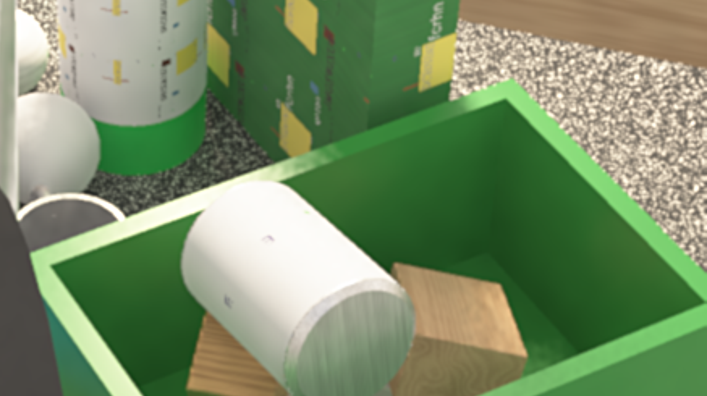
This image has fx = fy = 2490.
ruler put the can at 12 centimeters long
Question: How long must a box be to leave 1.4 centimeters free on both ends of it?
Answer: 14.8 centimeters

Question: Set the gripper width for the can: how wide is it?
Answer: 6.9 centimeters

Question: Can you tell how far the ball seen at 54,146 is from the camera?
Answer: 137.2 centimeters

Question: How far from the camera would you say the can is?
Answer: 113.8 centimeters

